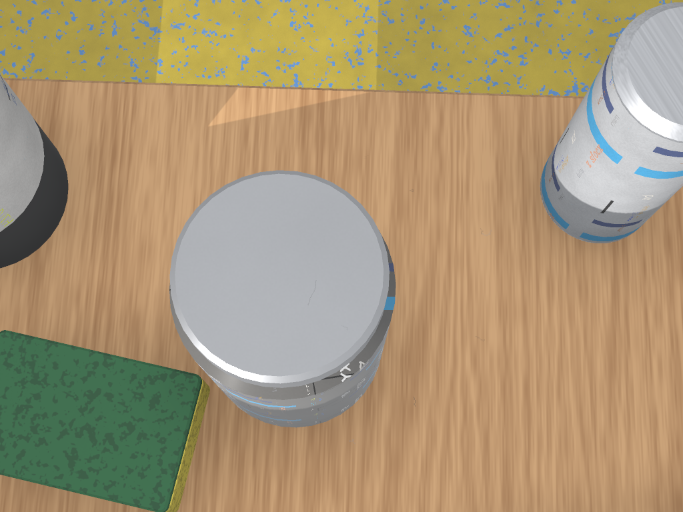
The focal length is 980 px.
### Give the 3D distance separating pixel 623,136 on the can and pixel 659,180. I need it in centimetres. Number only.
3

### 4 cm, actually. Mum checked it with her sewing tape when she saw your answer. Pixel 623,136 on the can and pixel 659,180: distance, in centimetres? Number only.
4

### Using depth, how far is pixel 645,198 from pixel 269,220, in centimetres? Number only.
21

